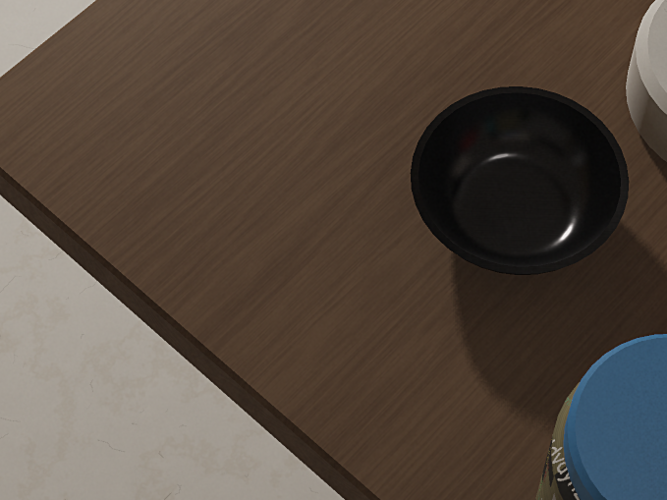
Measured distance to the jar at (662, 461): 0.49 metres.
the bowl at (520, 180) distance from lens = 0.67 metres
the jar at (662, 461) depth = 0.49 metres
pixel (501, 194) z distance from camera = 0.67 metres
